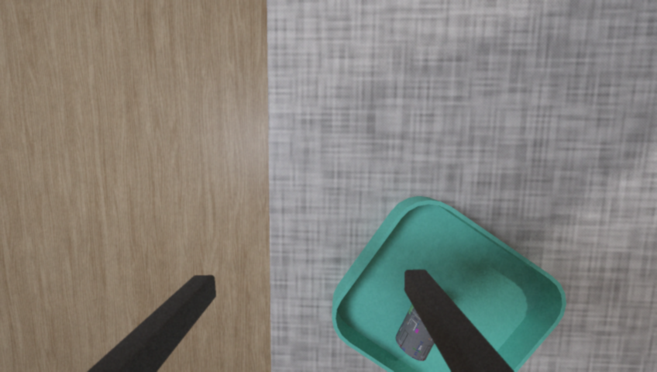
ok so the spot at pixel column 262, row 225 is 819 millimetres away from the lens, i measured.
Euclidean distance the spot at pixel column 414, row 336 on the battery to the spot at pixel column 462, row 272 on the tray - 63 millimetres
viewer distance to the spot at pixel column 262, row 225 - 819 millimetres
